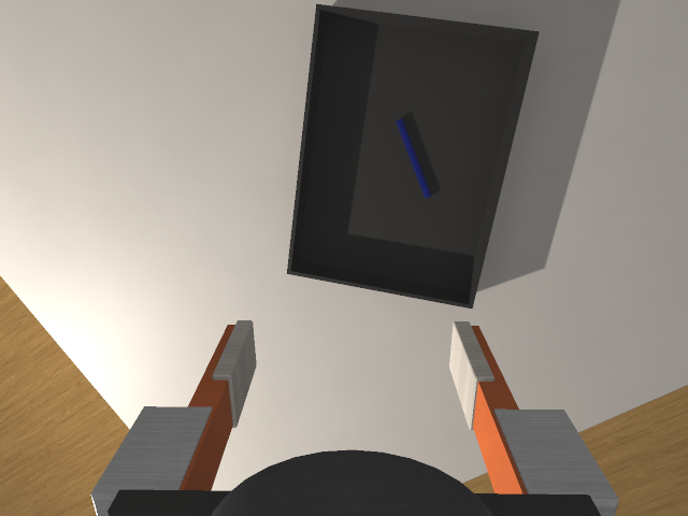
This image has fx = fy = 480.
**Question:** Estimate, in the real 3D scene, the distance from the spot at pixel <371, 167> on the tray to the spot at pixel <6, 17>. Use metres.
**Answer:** 0.404

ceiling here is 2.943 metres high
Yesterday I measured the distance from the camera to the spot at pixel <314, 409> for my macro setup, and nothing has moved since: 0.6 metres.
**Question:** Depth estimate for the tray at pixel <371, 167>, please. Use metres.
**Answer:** 0.501

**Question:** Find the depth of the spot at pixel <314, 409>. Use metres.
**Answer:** 0.6

